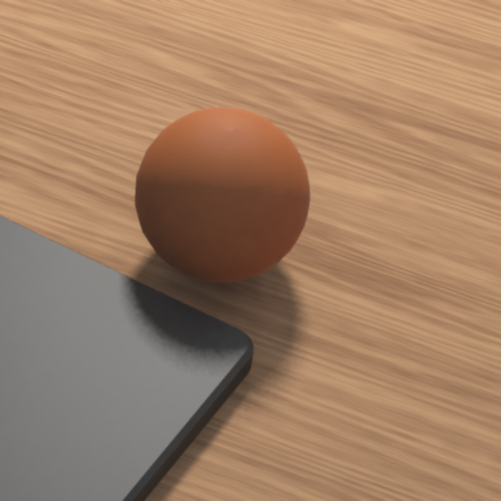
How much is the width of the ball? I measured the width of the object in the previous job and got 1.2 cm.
6.2 cm
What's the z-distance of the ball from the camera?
69 cm
